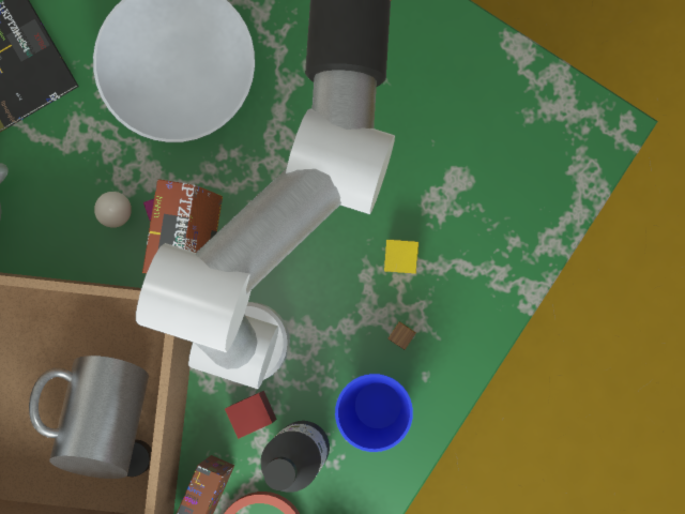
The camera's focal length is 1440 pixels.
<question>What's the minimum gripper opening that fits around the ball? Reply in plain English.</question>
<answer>The ball has a width of 0.04 m.</answer>
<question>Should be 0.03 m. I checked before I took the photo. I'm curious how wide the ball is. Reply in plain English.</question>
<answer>The width across the ball works out to 0.03 m.</answer>
